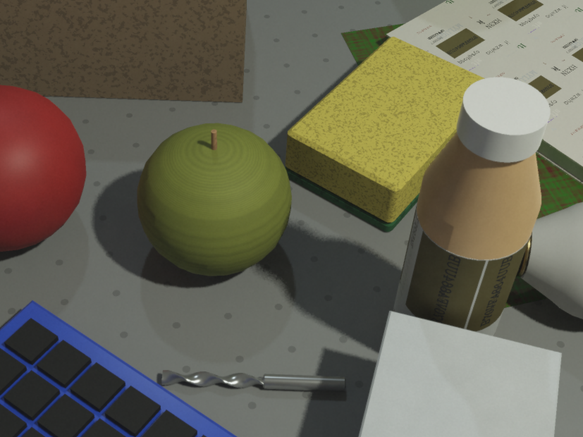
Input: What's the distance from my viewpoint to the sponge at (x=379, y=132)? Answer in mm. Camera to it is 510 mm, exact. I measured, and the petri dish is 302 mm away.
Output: 510 millimeters
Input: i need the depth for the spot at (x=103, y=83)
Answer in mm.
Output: 559 millimeters
